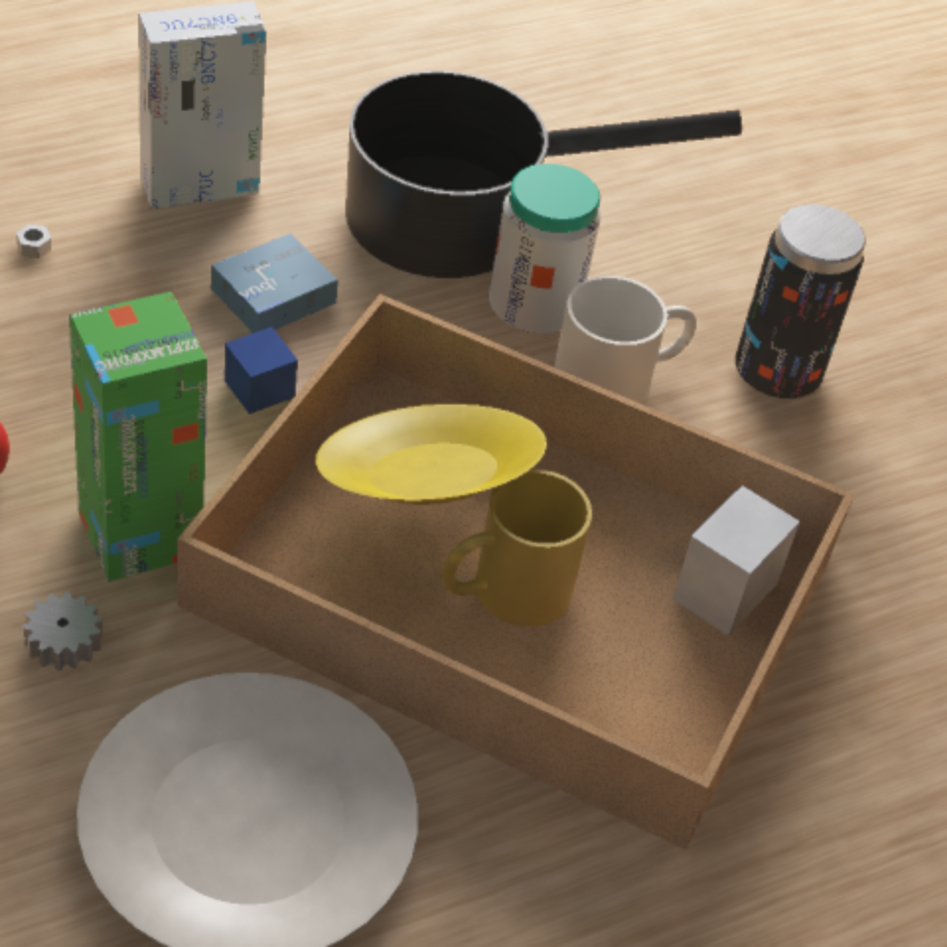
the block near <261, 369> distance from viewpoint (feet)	5
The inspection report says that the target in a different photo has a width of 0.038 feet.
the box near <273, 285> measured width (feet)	0.3
